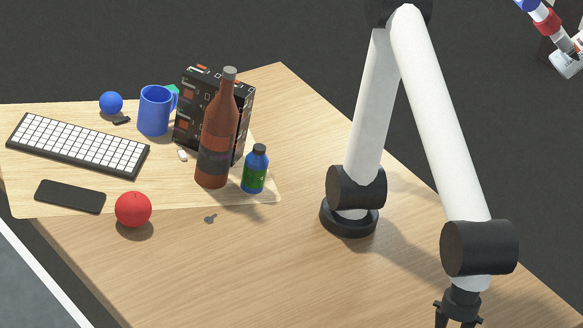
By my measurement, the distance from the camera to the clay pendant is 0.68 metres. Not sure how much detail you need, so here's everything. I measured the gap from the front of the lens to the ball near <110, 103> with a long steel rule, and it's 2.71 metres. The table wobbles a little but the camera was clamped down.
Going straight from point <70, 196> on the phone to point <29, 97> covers 1.62 metres.
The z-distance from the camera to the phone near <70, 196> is 2.5 metres.
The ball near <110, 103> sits 2.71 metres from the camera.
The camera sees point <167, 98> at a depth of 2.71 metres.
